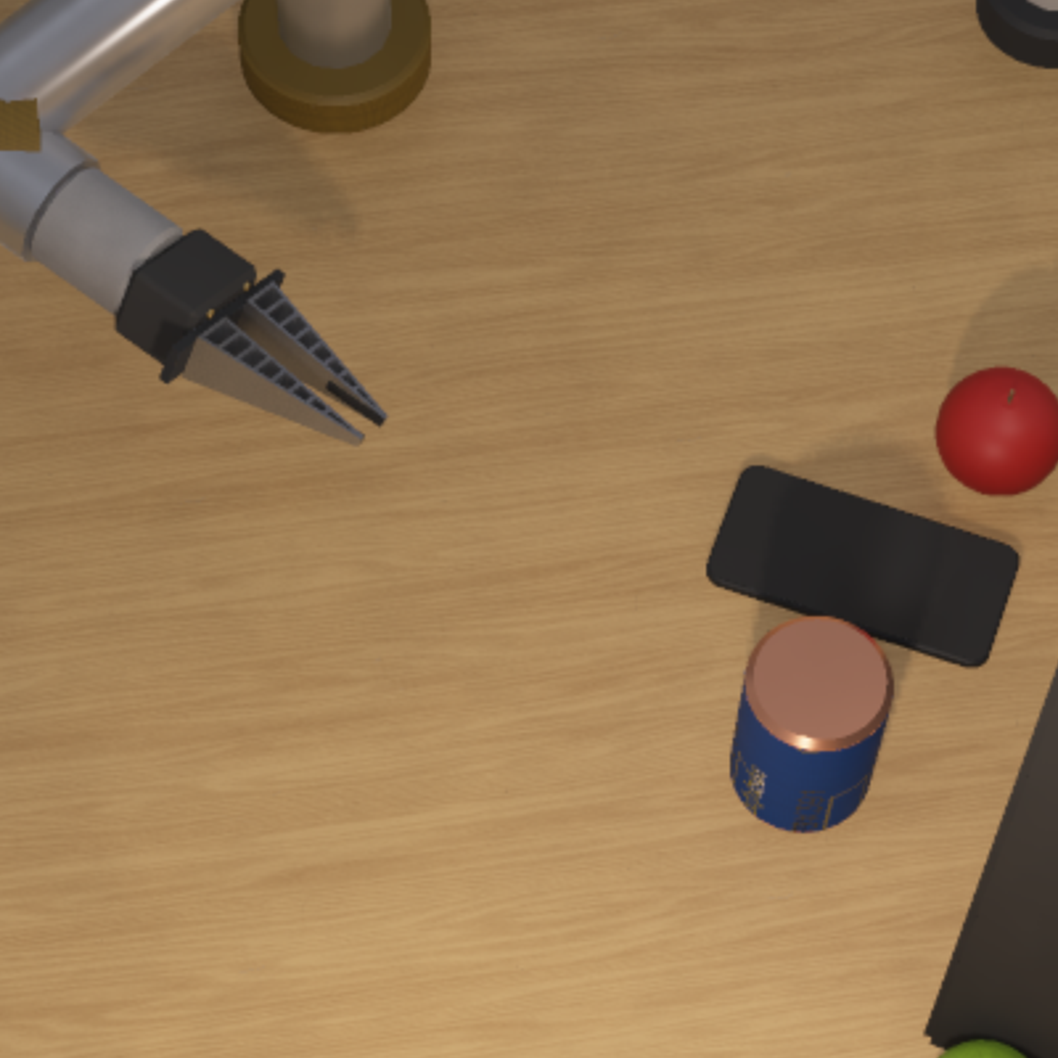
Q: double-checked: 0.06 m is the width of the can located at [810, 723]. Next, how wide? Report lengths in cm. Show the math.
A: Actual size = 6.0 cm (given)
There's nothing to calculate: the width is 6.0 cm.
